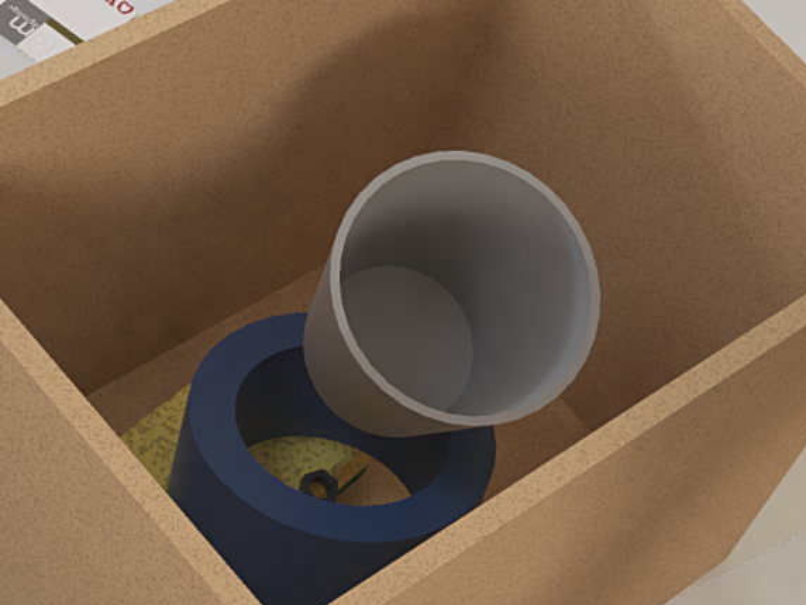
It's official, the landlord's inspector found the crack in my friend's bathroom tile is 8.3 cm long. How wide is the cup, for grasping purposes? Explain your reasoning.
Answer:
Depth ≈ 87.4 cm
Edge pixels: (310, 309), (597, 270)
Apparent size = sqrt((597 - 310)^2 + (309 - 270)^2) = 290 px
Focal length ≈ 2670 px
True size = depth * apparent size / focal length = 87.4 * 290 / 2670 = 9.5 cm
